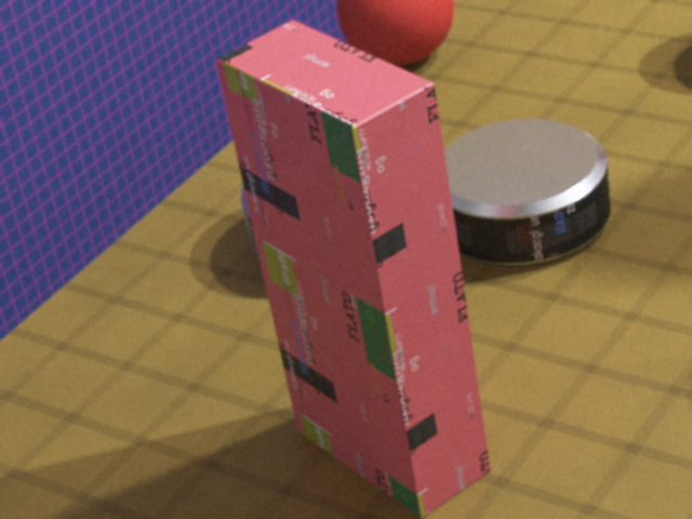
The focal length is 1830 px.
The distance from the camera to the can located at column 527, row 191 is 0.85 meters.
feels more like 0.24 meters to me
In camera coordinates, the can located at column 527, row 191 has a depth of 0.85 meters.
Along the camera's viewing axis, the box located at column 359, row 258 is 0.67 meters out.
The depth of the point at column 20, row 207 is 1.11 meters.
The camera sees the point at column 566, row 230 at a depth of 0.85 meters.
